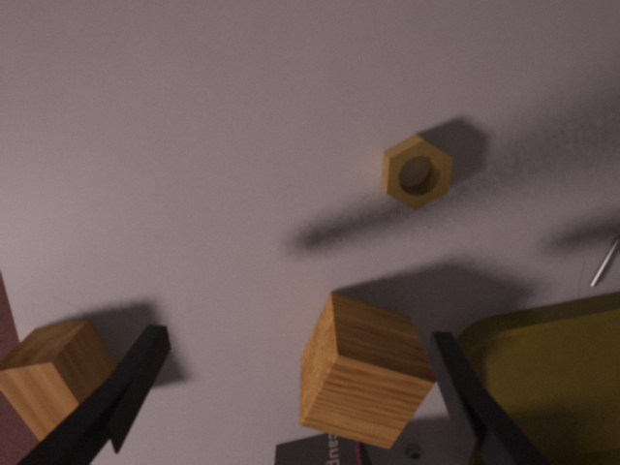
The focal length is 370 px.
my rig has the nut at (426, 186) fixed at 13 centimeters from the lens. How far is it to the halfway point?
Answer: That would be 6.5 centimeters.
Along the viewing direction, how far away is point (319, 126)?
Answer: The distance between the lens and point (319, 126) is 12.7 centimeters.
